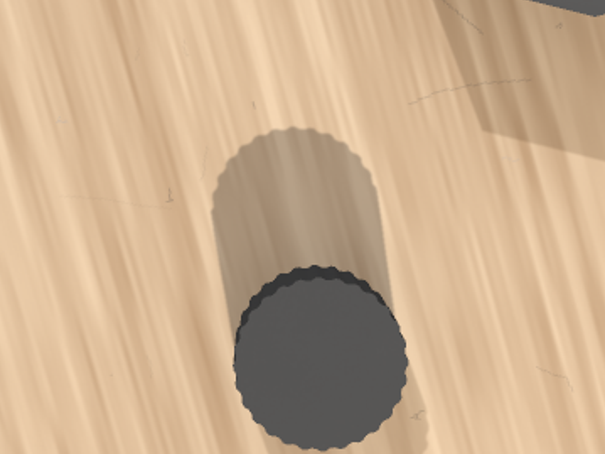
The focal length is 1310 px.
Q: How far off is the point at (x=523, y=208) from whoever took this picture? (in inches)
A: 11.1
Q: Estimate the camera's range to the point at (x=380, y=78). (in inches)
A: 11
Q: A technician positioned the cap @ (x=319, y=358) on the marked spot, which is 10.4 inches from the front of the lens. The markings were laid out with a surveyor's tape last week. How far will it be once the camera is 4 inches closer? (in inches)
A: 6.4
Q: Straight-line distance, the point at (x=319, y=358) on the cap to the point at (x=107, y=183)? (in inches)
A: 2.3
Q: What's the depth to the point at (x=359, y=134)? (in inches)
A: 11
